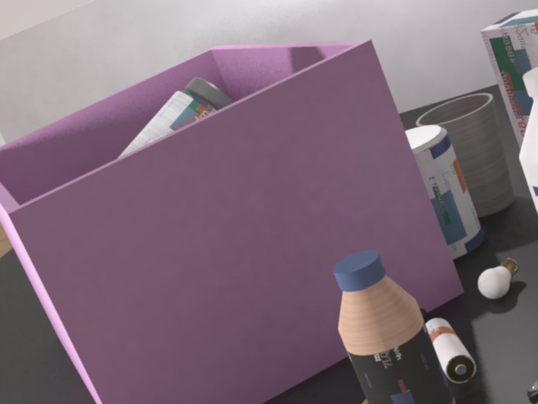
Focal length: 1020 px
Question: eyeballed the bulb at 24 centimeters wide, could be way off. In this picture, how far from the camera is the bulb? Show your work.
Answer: Actual span ≈ 2.0 cm
Endpoints: (493, 268), (506, 291)
Span in pixels = sqrt((506 - 493)^2 + (291 - 268)^2) = 26 px
Distance from the camera = focal length * actual span / span in pixels = 1020 * 2.0 / 26 = 78.5 cm
